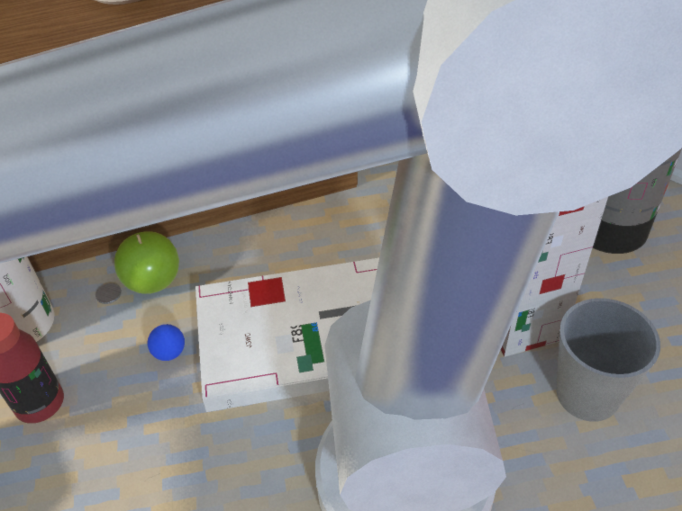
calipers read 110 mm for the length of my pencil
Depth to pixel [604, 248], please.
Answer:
749 mm
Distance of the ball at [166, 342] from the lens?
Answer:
663 mm
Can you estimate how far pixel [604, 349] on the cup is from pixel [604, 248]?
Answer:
144 mm
